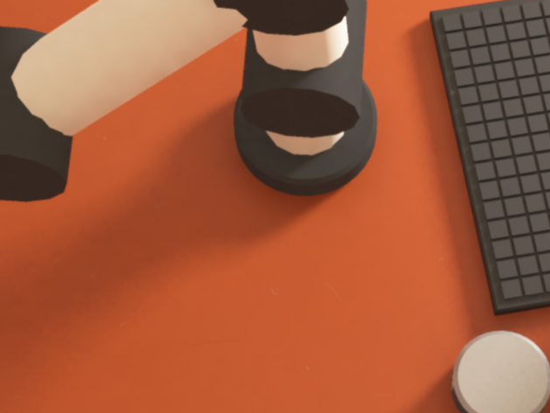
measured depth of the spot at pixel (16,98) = 1.41 metres.
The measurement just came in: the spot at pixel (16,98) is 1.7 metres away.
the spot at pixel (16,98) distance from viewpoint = 1.7 metres.
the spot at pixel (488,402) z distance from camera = 1.87 metres.
